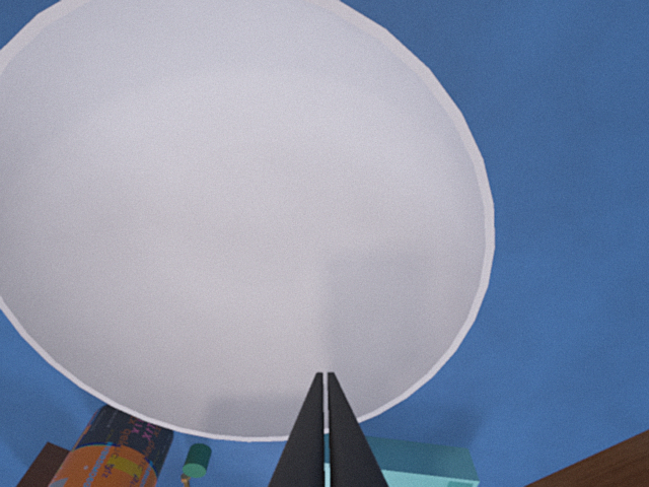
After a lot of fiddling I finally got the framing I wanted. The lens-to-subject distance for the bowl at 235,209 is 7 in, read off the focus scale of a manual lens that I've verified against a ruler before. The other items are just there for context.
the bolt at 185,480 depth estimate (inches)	11
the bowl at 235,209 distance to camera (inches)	7
